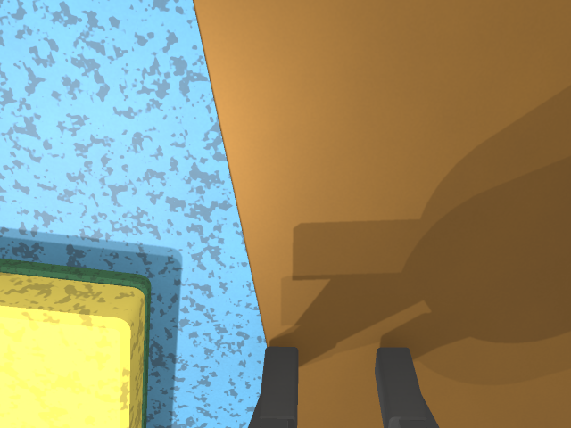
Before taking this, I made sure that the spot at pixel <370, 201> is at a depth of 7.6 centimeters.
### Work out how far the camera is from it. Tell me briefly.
The range from the camera to the spot at pixel <370, 201> is 7.6 centimeters.

